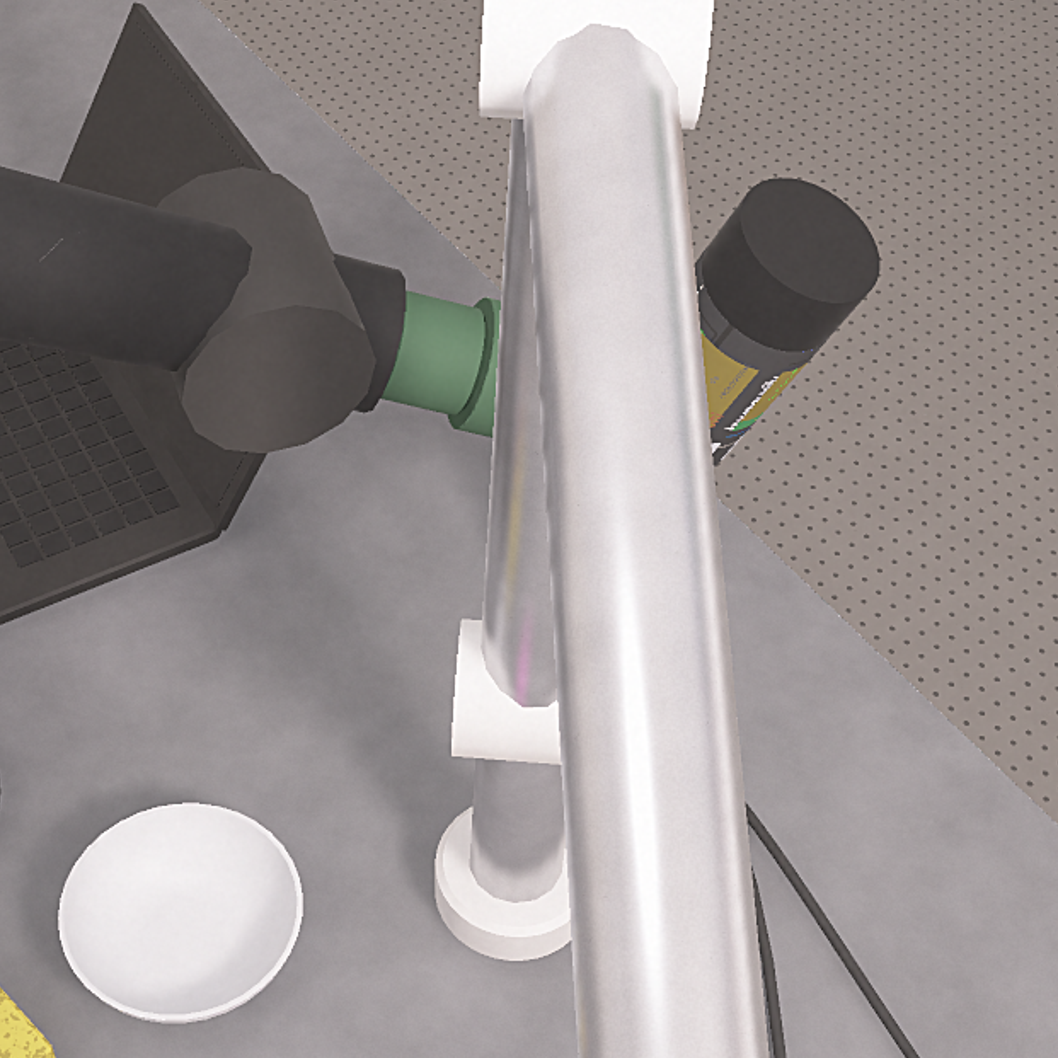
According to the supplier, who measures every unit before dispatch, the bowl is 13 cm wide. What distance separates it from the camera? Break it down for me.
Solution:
Physical size ≈ 13.0 cm (your figure)
Edges: (71, 967), (291, 857)
Size in pixels = √((291 - 71)² + (967 - 857)²) = 246 px
Focal length ≈ 1870 px
Distance from the camera = focal length × physical size / size in pixels = 1870 × 13.0 / 246 = 98.8 cm
